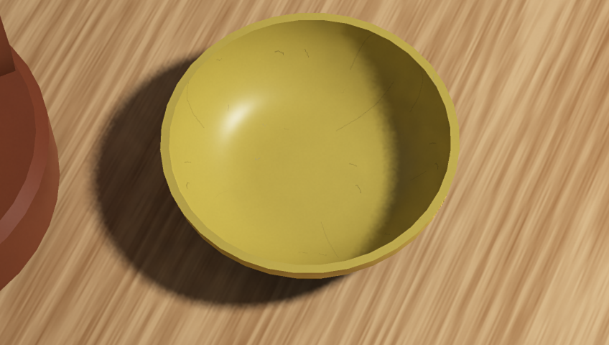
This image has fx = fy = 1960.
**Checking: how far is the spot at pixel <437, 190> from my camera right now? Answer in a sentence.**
The spot at pixel <437, 190> has a depth from the camera of 26.2 inches.

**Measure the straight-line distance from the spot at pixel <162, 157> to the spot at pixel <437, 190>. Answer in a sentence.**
In the real scene, the spot at pixel <162, 157> and the spot at pixel <437, 190> are separated by 3.7 inches, point to point.

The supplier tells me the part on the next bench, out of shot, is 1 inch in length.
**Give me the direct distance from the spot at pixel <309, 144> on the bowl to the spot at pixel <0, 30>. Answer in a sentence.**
From the spot at pixel <309, 144> on the bowl to the spot at pixel <0, 30> it is 6.3 inches.

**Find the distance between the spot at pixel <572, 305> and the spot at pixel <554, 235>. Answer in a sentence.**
The straight-line distance between the spot at pixel <572, 305> and the spot at pixel <554, 235> is 1.1 inches.

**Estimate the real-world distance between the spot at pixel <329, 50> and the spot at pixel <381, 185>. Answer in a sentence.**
The straight-line distance between the spot at pixel <329, 50> and the spot at pixel <381, 185> is 2.1 inches.

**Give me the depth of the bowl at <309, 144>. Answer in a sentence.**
Along the camera's viewing axis, the bowl at <309, 144> is 27.4 inches out.

